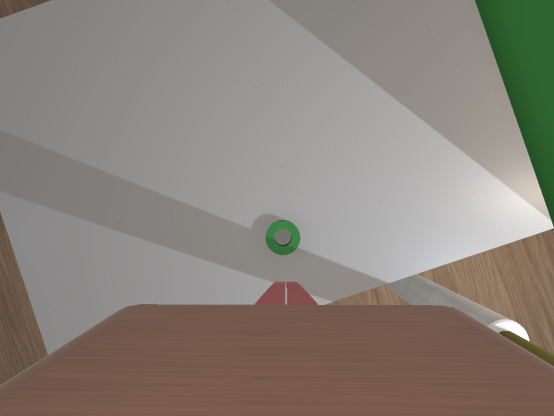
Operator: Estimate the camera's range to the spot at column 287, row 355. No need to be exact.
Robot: About 5 cm.
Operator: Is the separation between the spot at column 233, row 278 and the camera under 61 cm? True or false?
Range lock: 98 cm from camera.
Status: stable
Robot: False.
